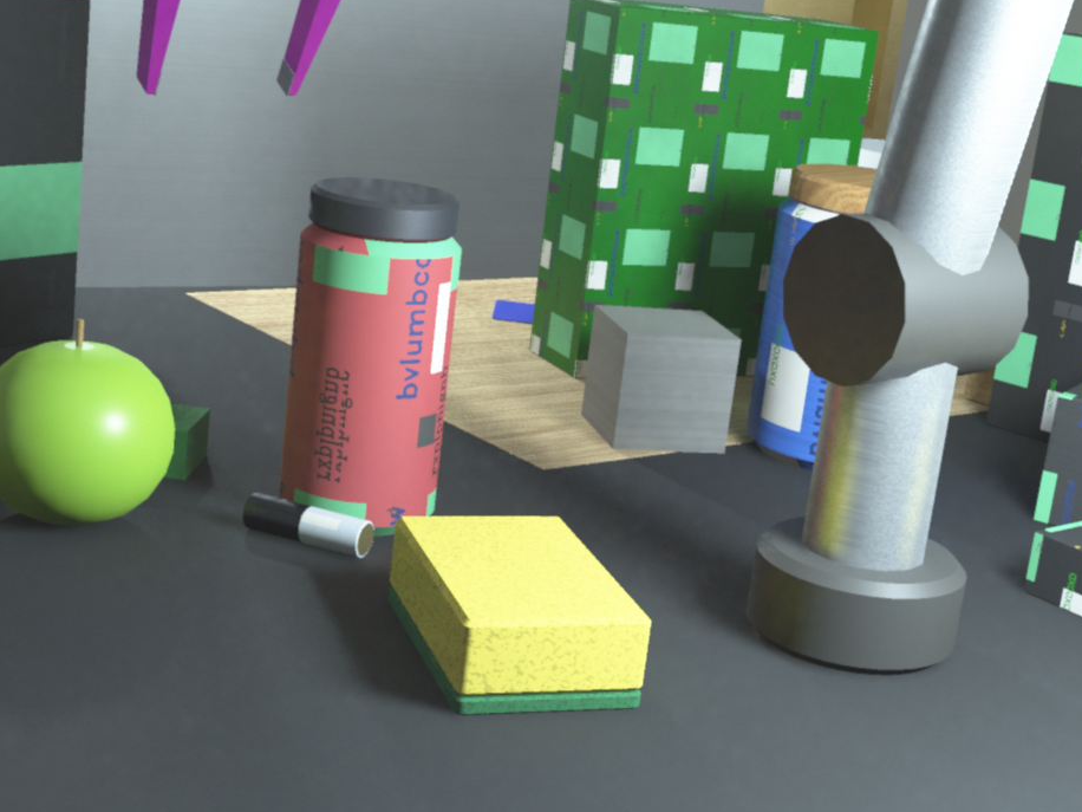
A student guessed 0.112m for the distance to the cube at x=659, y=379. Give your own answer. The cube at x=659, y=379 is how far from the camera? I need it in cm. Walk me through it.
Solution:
Real span ~ 7.5 cm
Edges: (587, 371), (733, 389)
Apparent span = sqrt((733 - 587)**2 + (389 - 371)**2) = 147 px
Focal length ~ 1850 px
Depth = focal length * real span / apparent span = 1850 * 7.5 / 147 = 94.4 cm
